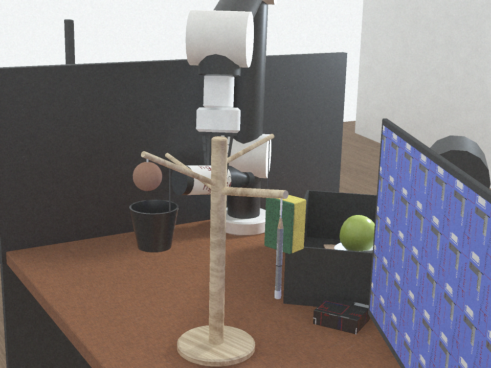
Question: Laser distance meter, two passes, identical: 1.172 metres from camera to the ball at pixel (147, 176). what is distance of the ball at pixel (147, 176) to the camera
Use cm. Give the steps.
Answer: Depth ≈ 117.2 cm (from the question)
There's nothing to calculate: the depth is 117.2 cm.
